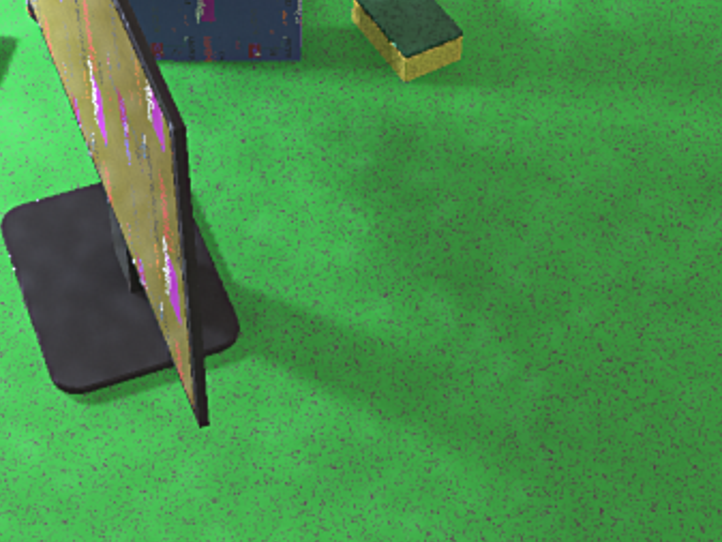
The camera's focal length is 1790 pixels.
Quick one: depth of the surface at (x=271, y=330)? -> 1.56 metres
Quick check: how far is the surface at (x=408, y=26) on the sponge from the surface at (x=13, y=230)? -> 0.44 metres
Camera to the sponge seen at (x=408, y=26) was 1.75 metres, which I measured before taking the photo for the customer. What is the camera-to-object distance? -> 1.75 metres
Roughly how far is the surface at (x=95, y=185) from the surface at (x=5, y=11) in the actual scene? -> 0.27 metres
